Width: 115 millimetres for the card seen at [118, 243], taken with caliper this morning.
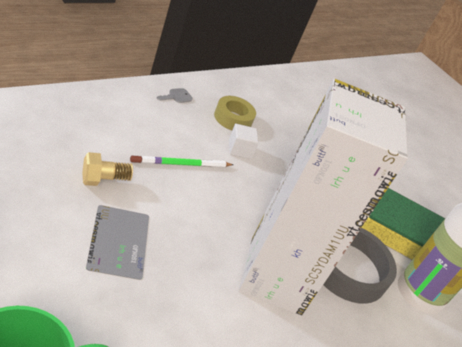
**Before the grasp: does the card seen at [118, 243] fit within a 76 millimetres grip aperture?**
No

